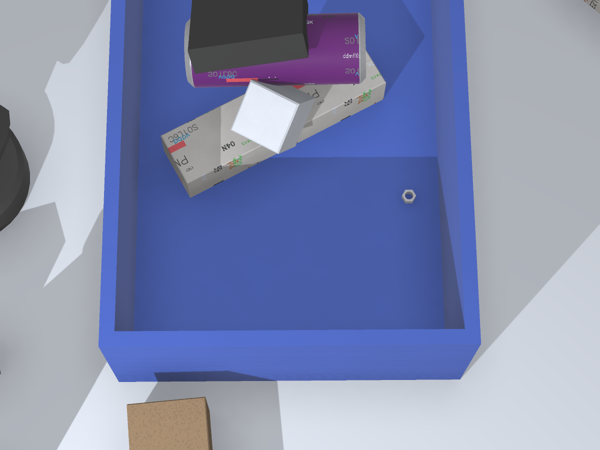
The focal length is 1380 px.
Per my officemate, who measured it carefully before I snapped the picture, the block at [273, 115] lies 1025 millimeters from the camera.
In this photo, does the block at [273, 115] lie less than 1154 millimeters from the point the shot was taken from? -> Yes.
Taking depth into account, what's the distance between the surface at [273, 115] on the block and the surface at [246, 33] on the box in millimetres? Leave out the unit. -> 65
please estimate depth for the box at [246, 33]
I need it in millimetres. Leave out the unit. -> 1000
